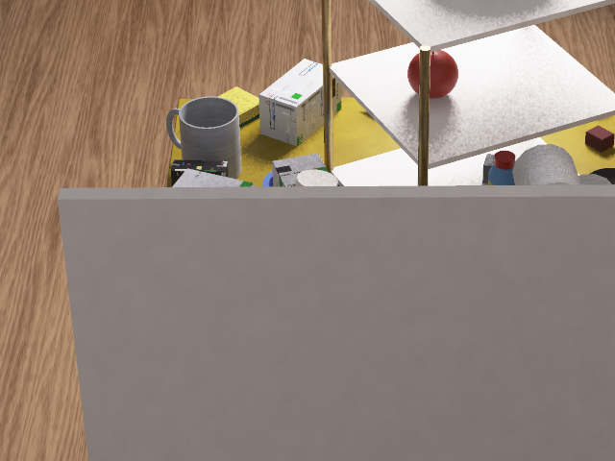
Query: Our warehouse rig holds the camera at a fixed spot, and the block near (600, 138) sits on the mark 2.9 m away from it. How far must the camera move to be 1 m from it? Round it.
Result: That would be 1.9 m.
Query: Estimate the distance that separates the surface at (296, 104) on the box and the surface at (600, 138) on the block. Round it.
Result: 0.5 m
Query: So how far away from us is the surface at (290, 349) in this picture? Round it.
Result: The depth is 2 m.
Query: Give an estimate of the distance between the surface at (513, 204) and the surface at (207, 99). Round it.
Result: I get 1.1 m.
